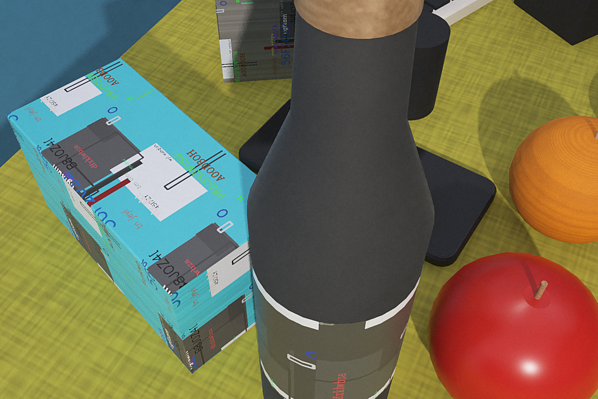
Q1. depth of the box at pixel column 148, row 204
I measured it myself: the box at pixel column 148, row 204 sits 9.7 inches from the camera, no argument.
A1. 9.7 inches

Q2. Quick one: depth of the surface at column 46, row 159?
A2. 10.3 inches

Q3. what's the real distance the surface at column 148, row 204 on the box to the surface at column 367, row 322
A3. 4.2 inches

